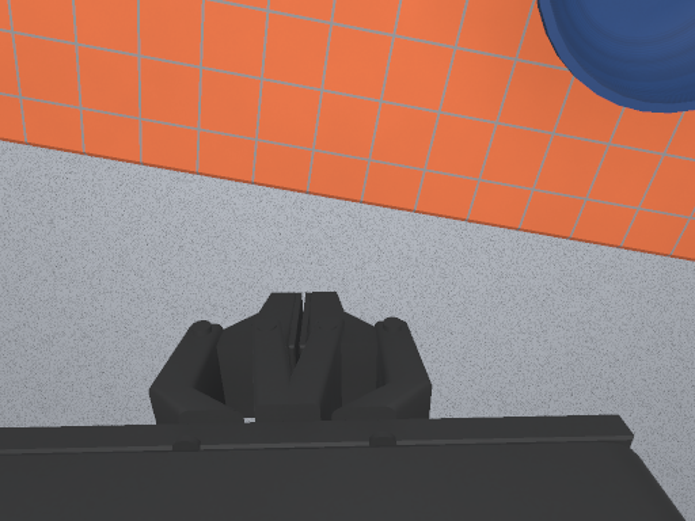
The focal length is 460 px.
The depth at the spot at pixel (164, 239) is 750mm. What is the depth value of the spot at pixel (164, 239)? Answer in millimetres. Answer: 750mm.
